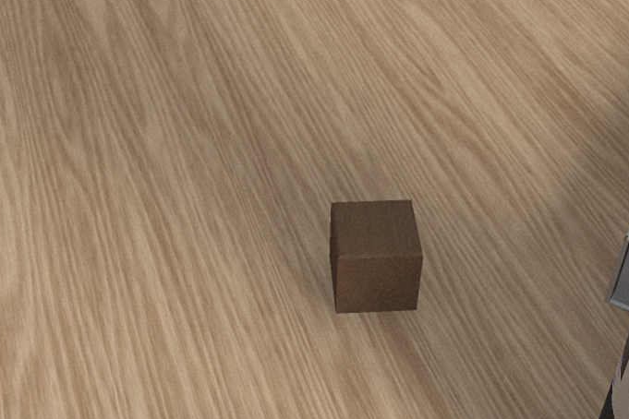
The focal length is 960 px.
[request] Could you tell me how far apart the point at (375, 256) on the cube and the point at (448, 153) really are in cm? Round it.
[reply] 11
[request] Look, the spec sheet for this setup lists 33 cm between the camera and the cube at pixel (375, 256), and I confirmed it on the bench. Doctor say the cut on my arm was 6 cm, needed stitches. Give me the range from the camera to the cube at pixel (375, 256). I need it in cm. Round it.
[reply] 33
